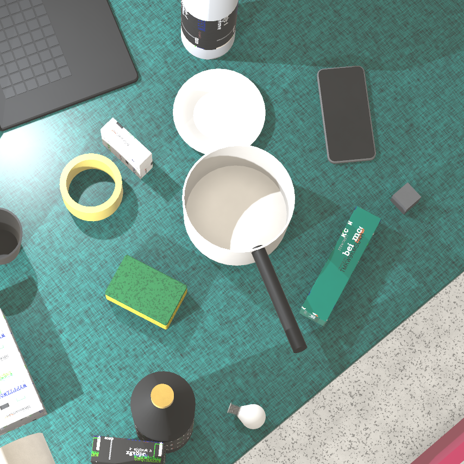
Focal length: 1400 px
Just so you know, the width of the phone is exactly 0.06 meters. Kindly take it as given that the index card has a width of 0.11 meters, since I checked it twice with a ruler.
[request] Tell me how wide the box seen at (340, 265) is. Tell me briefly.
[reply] The width across the box seen at (340, 265) works out to 0.03 meters.
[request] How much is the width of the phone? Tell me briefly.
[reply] In reality, the phone is 0.06 meters wide.
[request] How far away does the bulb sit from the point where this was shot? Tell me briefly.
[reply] Along the camera's viewing axis, the bulb is 1.63 meters out.
